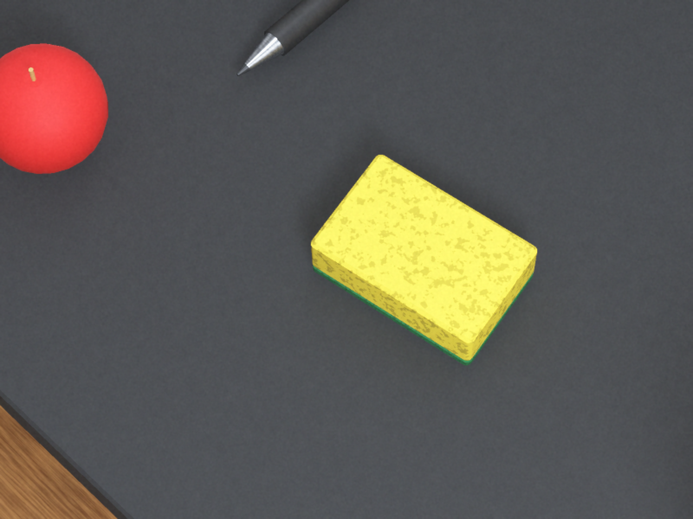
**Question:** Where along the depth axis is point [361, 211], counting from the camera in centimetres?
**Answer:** About 111.2 centimetres.

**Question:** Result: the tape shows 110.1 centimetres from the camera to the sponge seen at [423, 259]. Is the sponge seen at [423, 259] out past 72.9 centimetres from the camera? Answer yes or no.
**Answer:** yes

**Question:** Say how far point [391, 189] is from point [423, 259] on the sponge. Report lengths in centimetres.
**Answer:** I get 4.4 centimetres.

